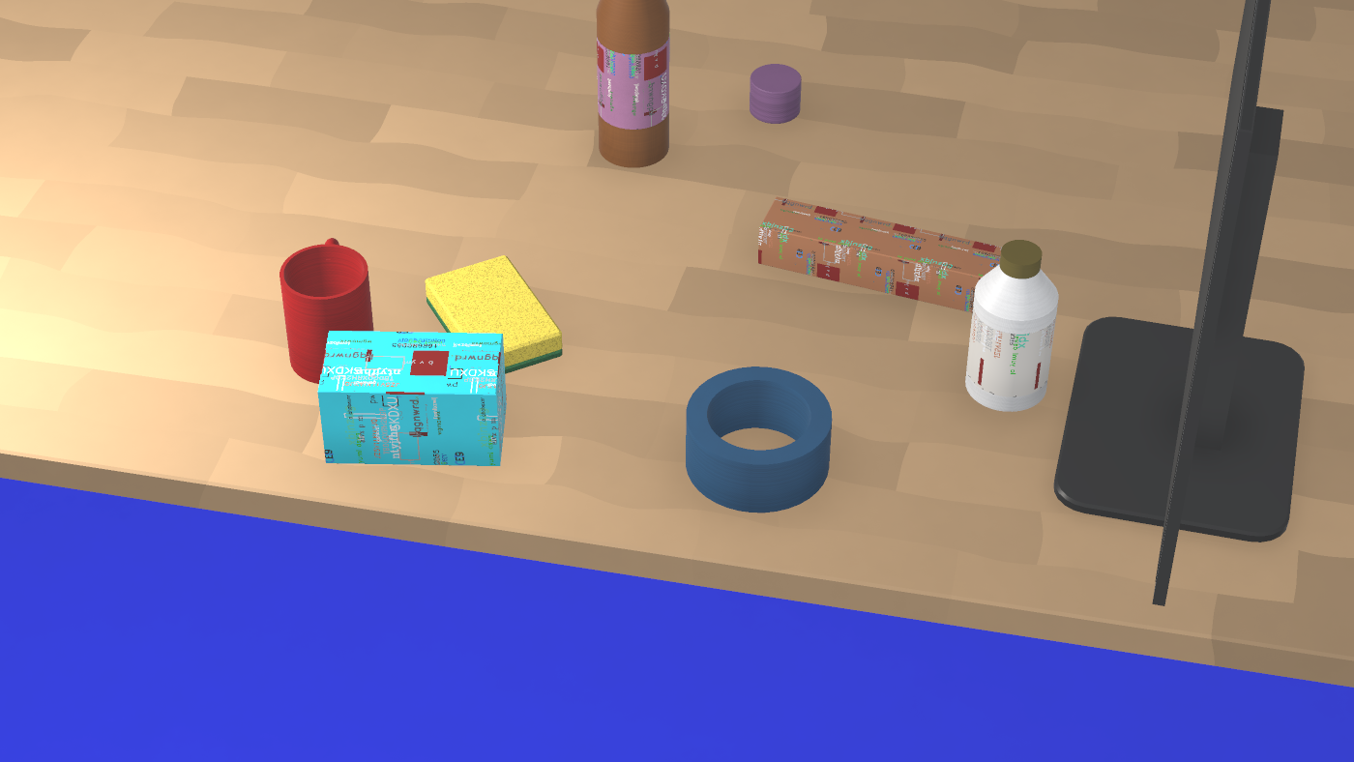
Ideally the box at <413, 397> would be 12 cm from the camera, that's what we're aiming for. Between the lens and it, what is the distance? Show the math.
True size ≈ 13.5 cm
Edge pixels: (318, 396), (506, 399)
Size in the image = √((506 - 318)² + (399 - 396)²) = 188 px
Focal length ≈ 2620 px
Depth = focal length × true size / size in the image = 2620 × 13.5 / 188 = 188.1 cm
